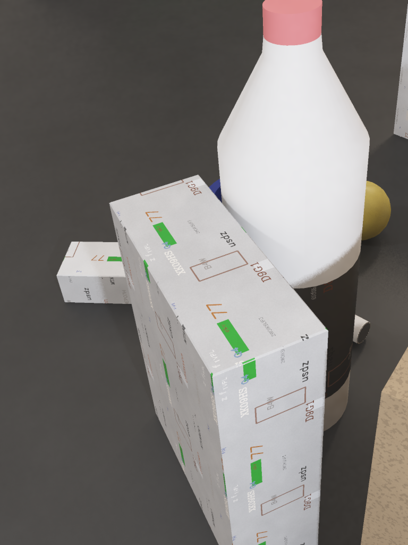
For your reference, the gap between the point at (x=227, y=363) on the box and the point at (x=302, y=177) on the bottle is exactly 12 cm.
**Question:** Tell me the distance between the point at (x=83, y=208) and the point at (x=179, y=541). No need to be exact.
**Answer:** From the point at (x=83, y=208) to the point at (x=179, y=541) it is 43 cm.

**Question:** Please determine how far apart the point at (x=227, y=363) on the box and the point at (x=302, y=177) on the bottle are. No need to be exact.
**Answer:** The 3D distance between the point at (x=227, y=363) on the box and the point at (x=302, y=177) on the bottle comes to 12 cm.

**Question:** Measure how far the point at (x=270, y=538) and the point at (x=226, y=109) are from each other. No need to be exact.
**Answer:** A string stretched from the point at (x=270, y=538) to the point at (x=226, y=109) would measure 66 cm.

